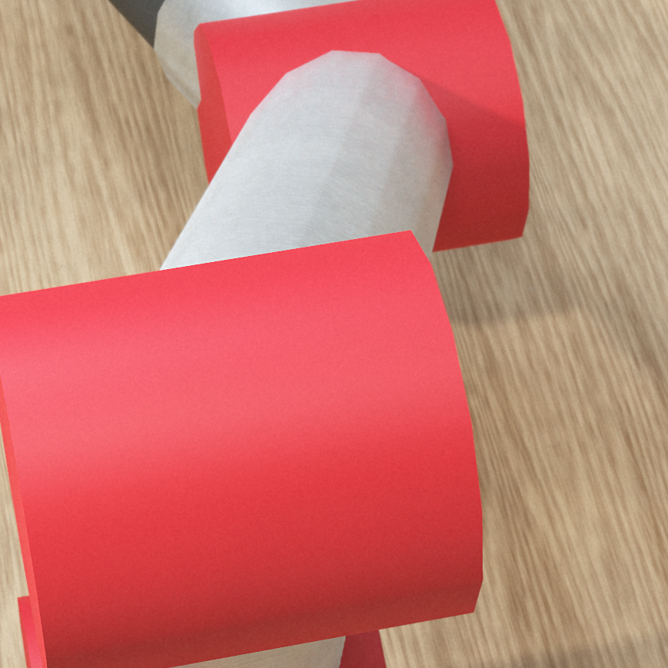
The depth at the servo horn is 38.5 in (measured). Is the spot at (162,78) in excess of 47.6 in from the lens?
no
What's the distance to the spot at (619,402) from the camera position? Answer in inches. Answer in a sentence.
It's roughly 37.5 in from the lens.
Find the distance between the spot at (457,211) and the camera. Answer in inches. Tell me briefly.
Around 32.8 in.
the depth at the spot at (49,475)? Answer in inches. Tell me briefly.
Roughly 20.8 in from the viewpoint.
